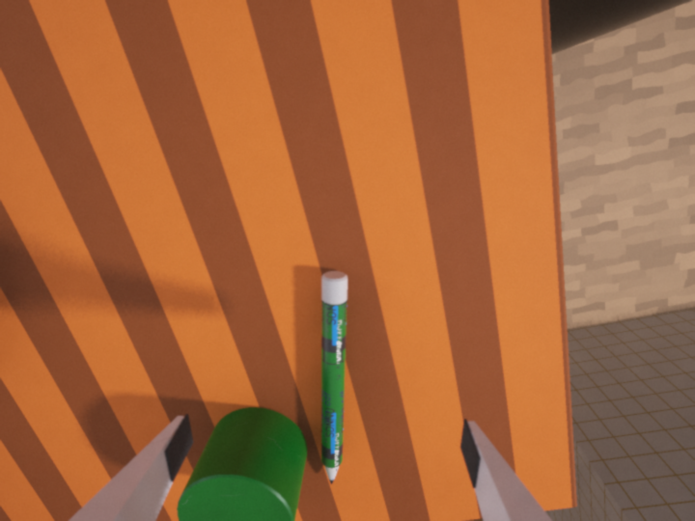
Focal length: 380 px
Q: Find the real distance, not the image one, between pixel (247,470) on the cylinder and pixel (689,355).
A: My estimate is 42 inches.
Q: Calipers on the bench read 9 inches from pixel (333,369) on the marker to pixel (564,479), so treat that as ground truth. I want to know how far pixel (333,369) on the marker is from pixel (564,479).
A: 9 inches
